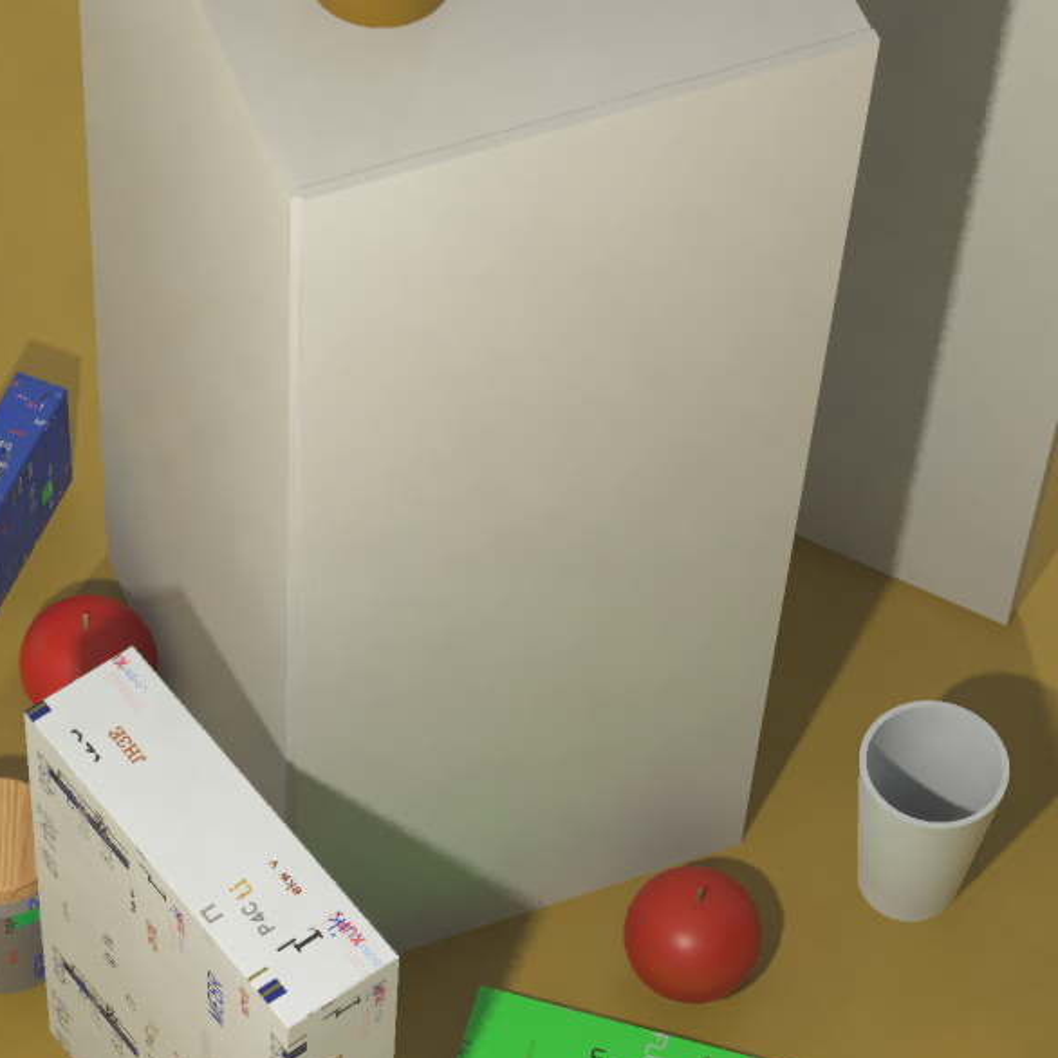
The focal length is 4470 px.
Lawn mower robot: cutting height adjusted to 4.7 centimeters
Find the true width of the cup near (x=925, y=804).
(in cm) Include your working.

Depth ~ 198.2 cm
Edges: (858, 809), (993, 813)
Size in the image = sqrt((993 - 858)**2 + (813 - 809)**2) = 135 px
Actual size = depth * size in the image / focal length = 198.2 * 135 / 4470 = 6.0 cm
